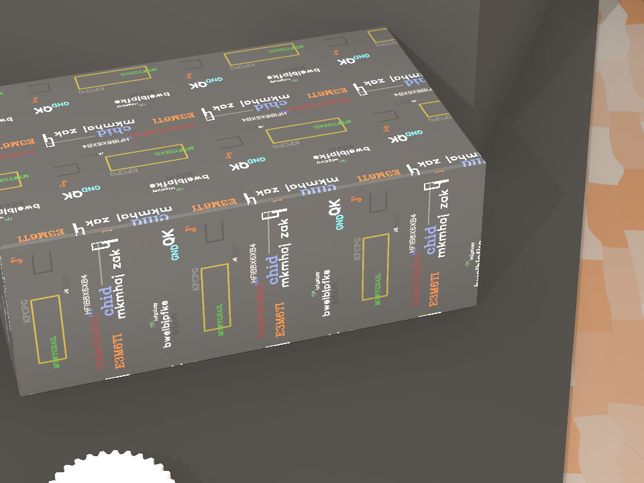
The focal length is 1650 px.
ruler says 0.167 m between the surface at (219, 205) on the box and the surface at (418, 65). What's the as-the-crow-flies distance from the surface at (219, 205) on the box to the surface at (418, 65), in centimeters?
It comes to 16.7 cm.
